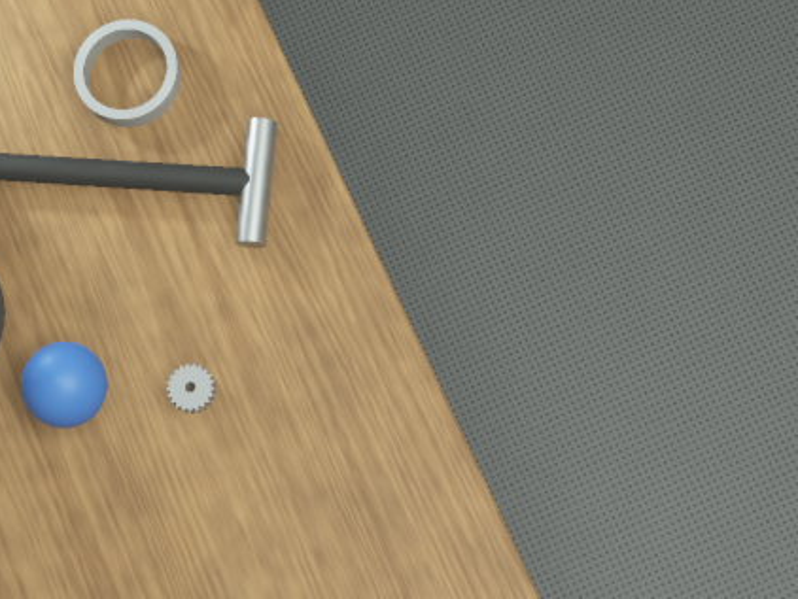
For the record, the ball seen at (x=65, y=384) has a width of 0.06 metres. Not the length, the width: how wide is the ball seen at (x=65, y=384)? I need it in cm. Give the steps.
Real size = 6.0 cm (from the question)
No estimate is needed, so the answer is 6.0 cm.
